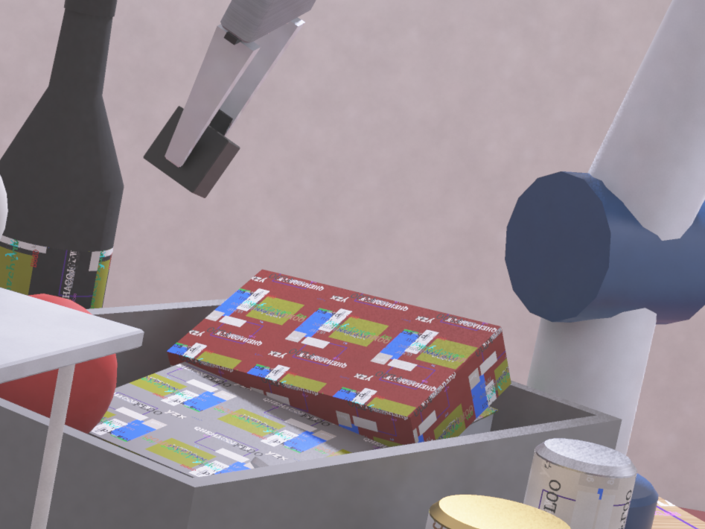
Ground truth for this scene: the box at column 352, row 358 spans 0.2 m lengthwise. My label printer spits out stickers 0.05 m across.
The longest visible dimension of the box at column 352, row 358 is 0.2 m.
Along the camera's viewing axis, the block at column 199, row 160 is 2.2 m out.
